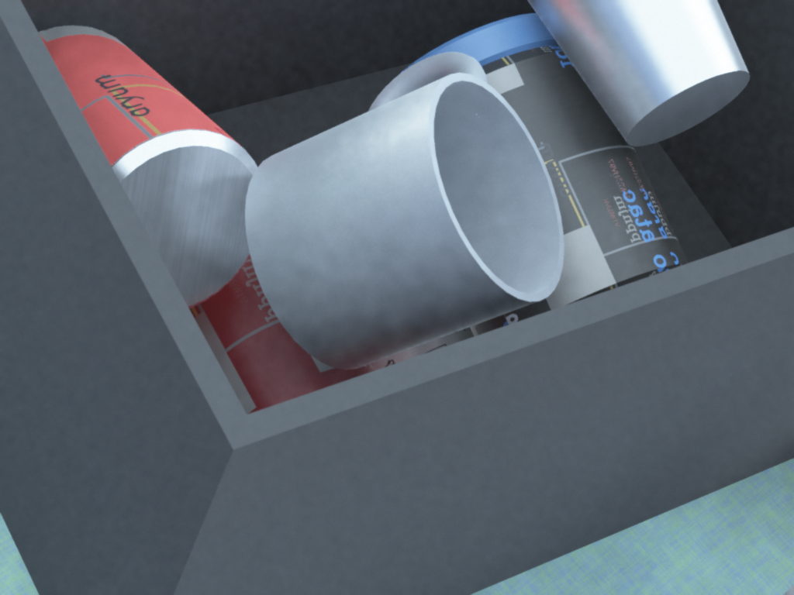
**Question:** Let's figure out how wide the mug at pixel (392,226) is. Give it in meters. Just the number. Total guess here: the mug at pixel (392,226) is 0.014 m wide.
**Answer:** 0.114

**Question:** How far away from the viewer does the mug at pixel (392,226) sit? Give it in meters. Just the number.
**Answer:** 0.624

